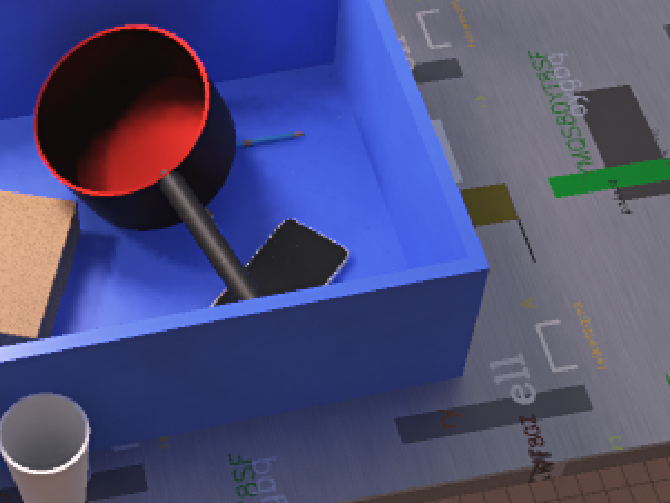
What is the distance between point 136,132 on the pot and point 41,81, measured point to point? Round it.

0.1 m

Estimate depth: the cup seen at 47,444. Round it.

1.3 m

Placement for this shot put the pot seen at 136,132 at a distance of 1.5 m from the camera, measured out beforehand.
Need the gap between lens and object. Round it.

1.5 m

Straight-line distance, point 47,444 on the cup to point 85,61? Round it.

0.4 m

